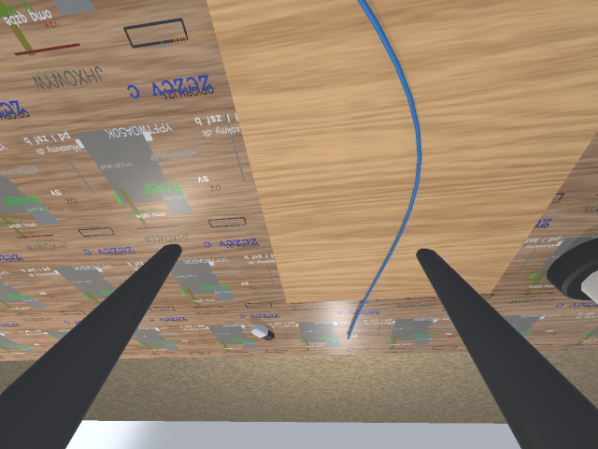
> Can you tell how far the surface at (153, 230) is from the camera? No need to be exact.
9 inches
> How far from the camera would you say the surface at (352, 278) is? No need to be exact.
11 inches
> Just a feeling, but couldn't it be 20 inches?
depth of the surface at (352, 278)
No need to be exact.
11 inches
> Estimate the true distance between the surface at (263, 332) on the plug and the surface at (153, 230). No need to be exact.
9 inches
